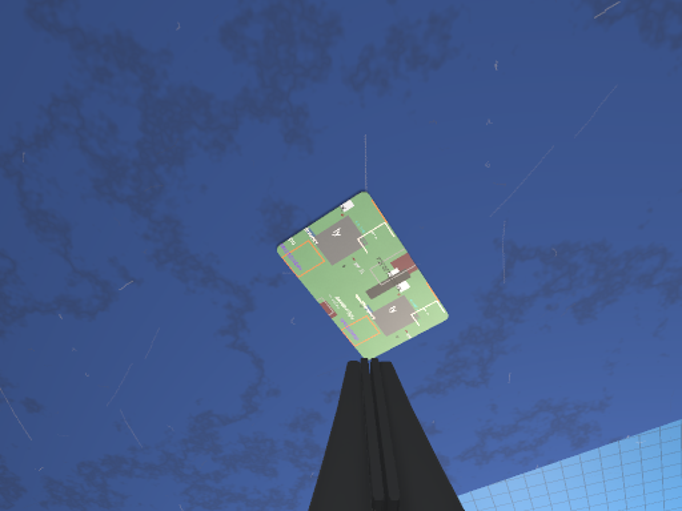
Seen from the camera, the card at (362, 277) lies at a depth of 19.7 cm.
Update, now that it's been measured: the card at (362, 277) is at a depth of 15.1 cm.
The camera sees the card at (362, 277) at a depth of 15.1 cm.
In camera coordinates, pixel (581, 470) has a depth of 20.1 cm.
